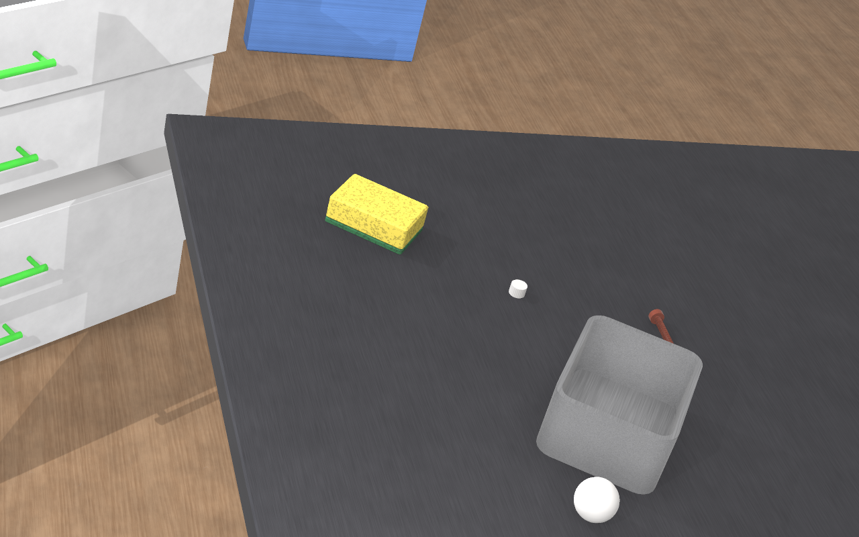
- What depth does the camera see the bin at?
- 1.39 meters
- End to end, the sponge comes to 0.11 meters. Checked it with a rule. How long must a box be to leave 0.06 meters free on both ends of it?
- 0.23 meters
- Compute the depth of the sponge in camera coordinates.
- 1.62 meters
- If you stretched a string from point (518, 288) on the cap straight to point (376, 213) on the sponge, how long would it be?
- 0.18 meters
